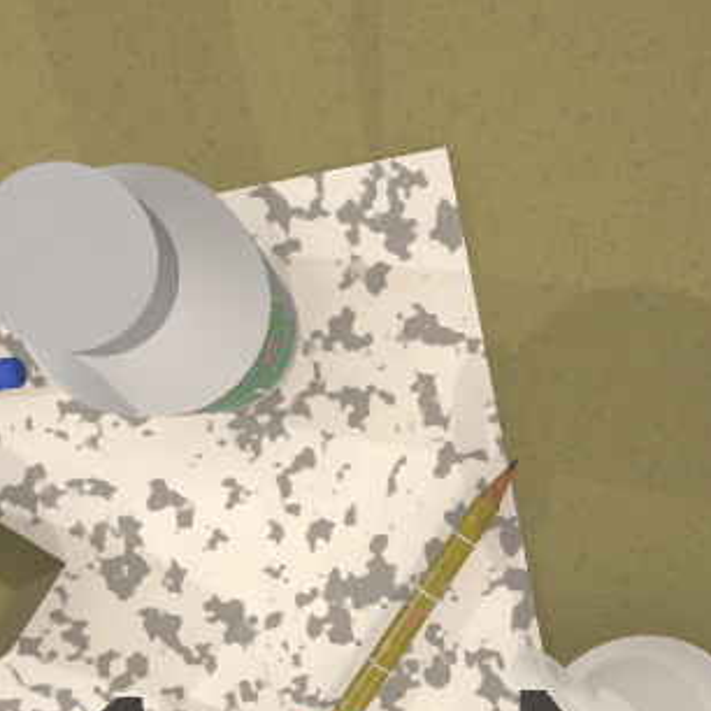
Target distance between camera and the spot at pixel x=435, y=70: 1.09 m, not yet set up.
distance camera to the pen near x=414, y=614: 0.22 m.
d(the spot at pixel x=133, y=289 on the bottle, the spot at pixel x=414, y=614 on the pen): 0.15 m.
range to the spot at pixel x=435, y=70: 0.25 m.
